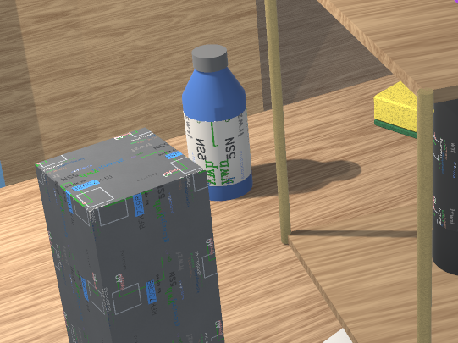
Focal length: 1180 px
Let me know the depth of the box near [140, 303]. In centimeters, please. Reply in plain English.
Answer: I'd say 68.2 centimetres.
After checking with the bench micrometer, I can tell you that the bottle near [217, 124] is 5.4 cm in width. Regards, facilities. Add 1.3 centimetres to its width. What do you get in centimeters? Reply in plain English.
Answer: That would be 6.7 centimetres.
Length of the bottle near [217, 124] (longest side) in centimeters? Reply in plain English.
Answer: It's 14 centimetres long.
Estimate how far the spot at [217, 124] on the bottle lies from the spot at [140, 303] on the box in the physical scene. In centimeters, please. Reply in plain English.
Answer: I get 36.7 centimetres.
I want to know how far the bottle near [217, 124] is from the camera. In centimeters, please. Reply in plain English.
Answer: 102.6 centimetres from the camera.
